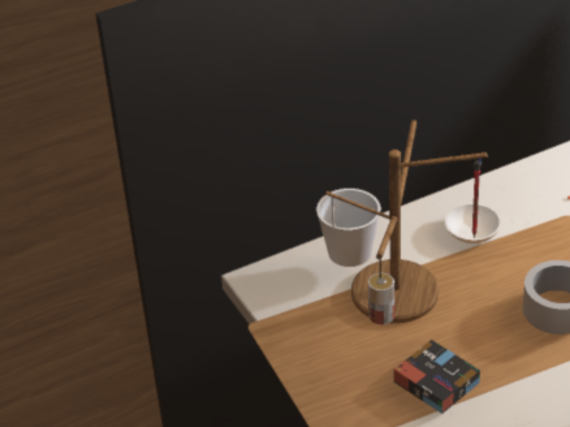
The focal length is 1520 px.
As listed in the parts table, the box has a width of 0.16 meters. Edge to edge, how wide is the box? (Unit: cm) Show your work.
True span ≈ 16.0 cm (given)
So the width is 16.0 cm.
